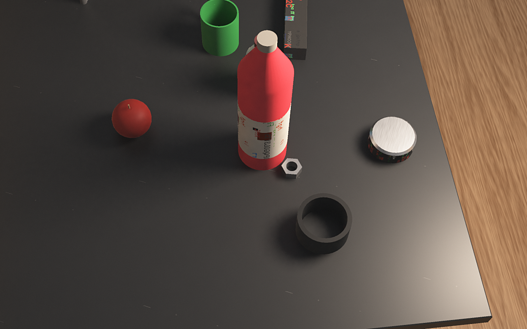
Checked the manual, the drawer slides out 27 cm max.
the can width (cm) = 8
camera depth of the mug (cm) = 138
